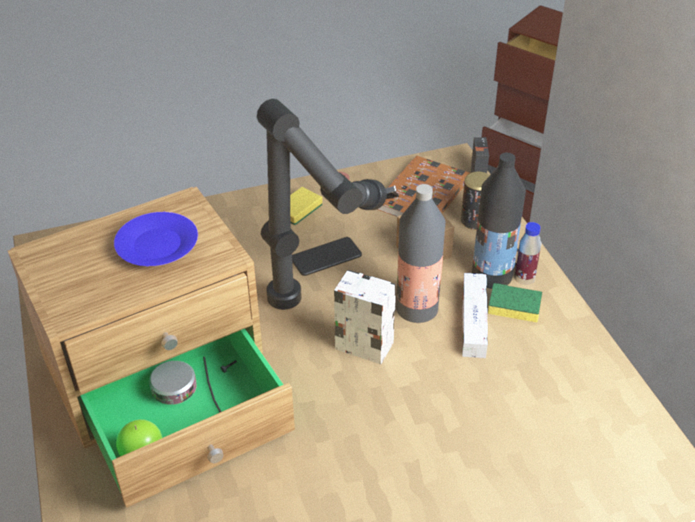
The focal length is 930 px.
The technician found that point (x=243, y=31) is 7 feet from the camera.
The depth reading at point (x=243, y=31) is 7 feet.
